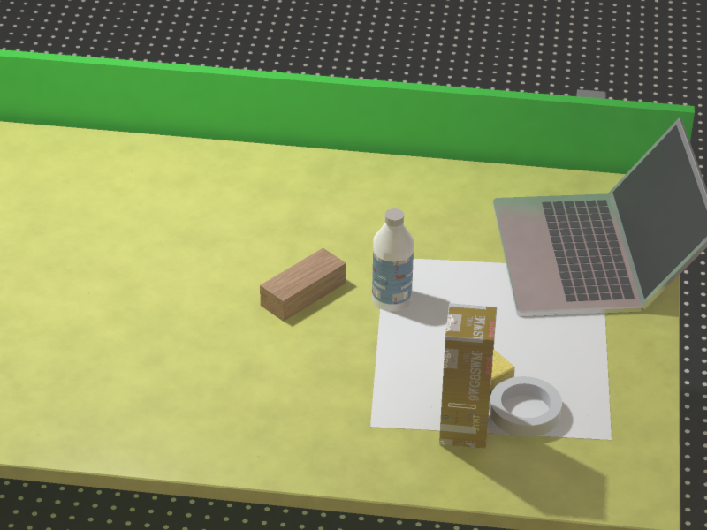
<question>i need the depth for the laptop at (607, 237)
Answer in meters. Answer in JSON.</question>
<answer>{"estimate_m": 3.35}</answer>
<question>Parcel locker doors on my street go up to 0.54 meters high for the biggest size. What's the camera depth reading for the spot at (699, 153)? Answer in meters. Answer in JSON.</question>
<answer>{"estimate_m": 4.77}</answer>
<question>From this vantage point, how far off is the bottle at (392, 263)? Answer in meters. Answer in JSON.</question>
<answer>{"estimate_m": 3.15}</answer>
